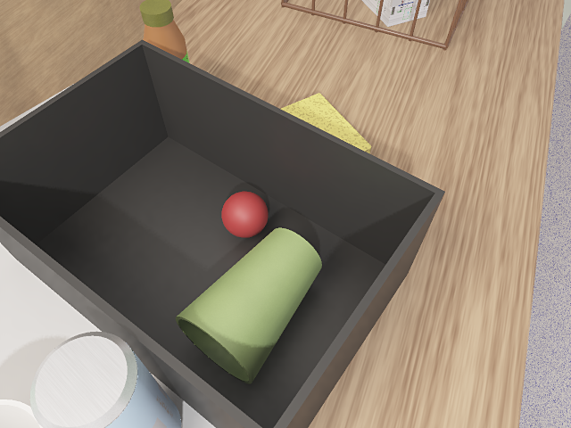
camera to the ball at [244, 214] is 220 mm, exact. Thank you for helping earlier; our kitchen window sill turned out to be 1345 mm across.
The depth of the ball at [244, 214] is 220 mm.
